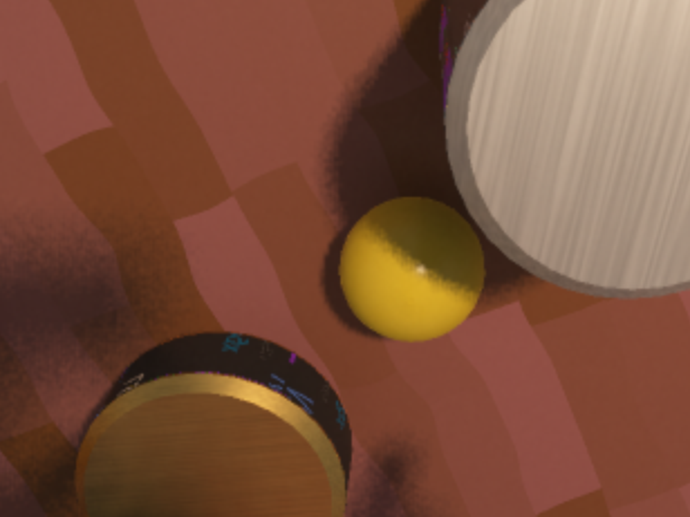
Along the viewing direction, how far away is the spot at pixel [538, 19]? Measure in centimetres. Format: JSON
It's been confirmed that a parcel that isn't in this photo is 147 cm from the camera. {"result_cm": 16.5}
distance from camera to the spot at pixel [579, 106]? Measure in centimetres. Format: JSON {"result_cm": 17.1}
